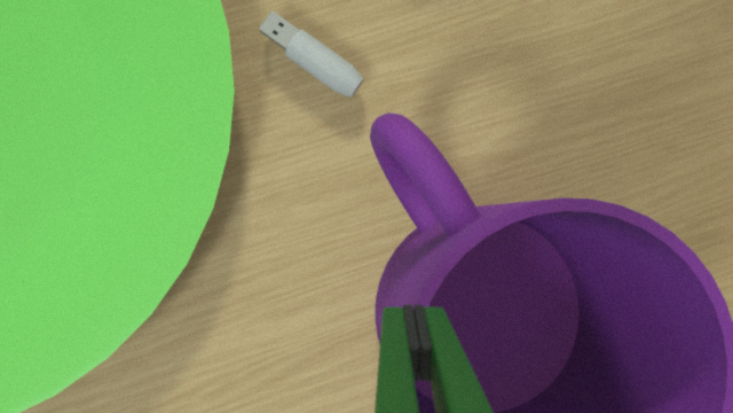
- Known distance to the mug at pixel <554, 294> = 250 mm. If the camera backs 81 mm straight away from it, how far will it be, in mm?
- It works out to 331 mm.
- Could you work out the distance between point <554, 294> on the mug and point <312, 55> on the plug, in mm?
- 151 mm
